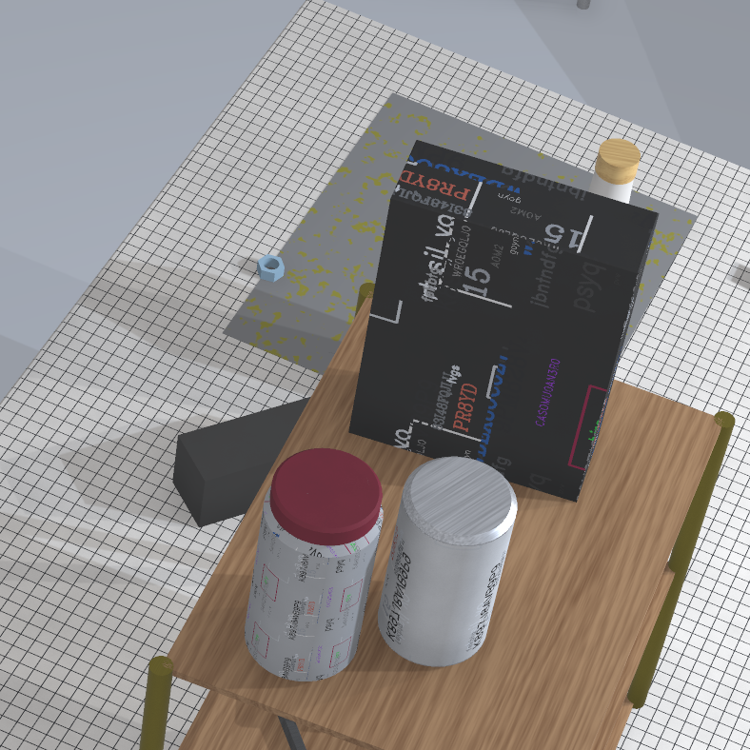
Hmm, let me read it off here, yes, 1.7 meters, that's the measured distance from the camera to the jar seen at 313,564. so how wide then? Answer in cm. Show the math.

Depth: about 170.0 cm (given)
Edges: (256, 553), (371, 576)
Apparent span = sqrt((371 - 256)^2 + (576 - 553)^2) = 117 px
Focal length: about 2950 px
Physical span = depth * apparent span / focal length = 170.0 * 117 / 2950 = 6.7 cm
